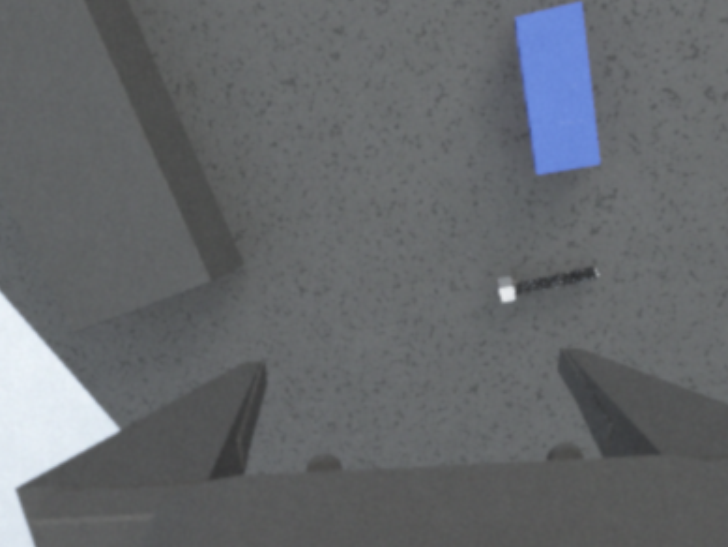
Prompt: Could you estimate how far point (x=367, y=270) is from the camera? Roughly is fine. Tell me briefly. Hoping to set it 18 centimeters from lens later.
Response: Around 22 centimeters.

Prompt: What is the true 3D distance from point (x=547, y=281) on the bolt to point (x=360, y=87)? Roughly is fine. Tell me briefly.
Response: ~10 centimeters

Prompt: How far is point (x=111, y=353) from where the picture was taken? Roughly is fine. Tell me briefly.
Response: It's 27 centimeters away.

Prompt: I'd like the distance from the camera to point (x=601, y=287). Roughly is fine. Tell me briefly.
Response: Estimated at 20 centimeters.

